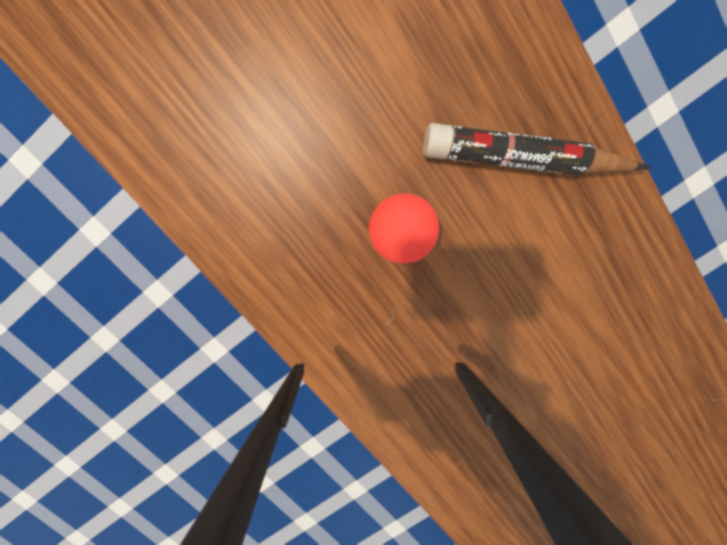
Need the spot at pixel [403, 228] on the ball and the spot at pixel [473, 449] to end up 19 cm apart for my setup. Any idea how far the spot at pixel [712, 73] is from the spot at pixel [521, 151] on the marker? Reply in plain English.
Approximately 12.6 cm.

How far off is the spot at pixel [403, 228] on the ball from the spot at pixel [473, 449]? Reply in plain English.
19.1 cm

